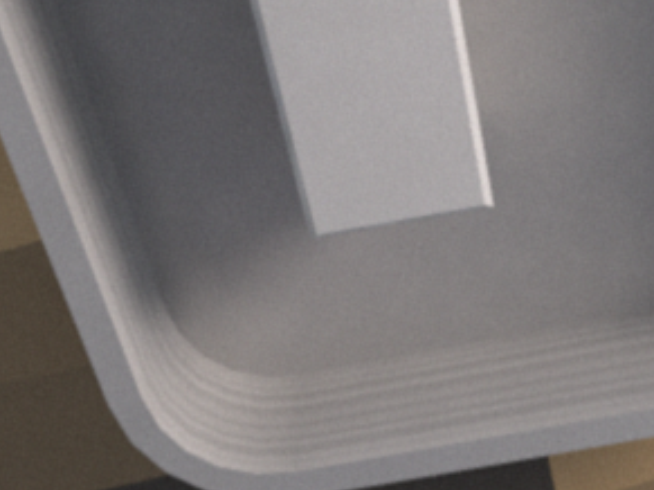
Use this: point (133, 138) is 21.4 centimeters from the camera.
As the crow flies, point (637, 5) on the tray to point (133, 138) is 9.2 centimeters.
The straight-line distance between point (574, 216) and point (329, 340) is 5.4 centimeters.
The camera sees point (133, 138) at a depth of 21.4 centimeters.
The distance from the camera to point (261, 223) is 22.3 centimeters.
